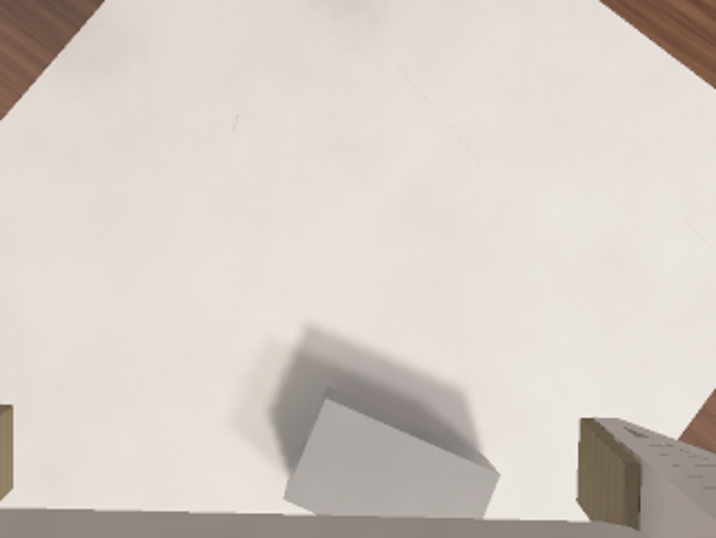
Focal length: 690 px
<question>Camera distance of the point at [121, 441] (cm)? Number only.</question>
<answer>26.7</answer>
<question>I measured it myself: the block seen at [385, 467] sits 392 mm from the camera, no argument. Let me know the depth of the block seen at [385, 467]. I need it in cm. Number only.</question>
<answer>39.2</answer>
